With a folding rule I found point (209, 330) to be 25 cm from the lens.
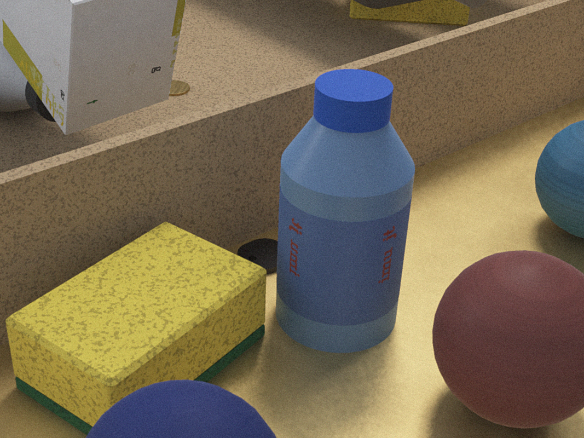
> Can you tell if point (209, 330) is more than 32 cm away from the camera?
No.
